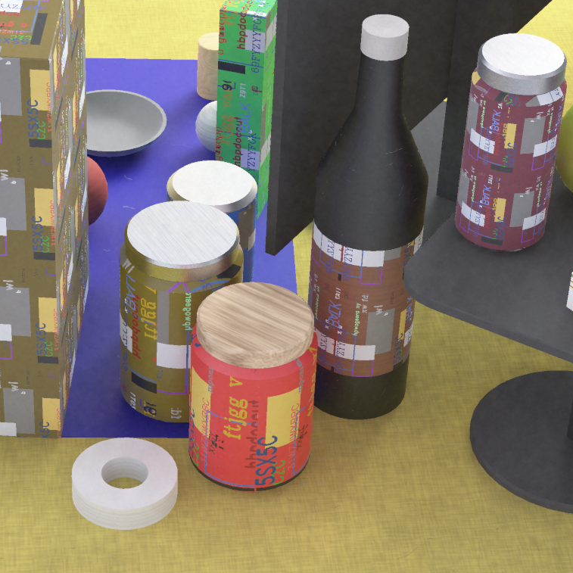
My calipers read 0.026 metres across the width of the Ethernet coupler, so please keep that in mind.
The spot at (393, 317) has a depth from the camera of 1.38 metres.
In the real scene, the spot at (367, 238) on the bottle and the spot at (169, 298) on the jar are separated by 0.14 metres, point to point.
